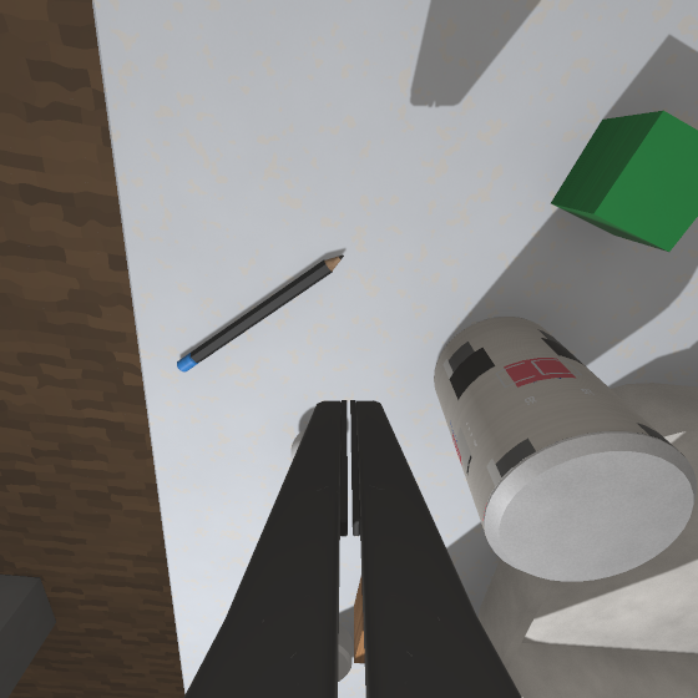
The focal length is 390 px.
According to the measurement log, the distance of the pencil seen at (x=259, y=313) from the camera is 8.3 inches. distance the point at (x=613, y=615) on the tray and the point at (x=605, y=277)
The segment joining the point at (x=613, y=615) on the tray and the point at (x=605, y=277) has a length of 12.2 inches.
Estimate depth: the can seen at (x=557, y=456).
In camera coordinates, the can seen at (x=557, y=456) has a depth of 4.9 inches.
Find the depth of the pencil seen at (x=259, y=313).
In camera coordinates, the pencil seen at (x=259, y=313) has a depth of 8.3 inches.
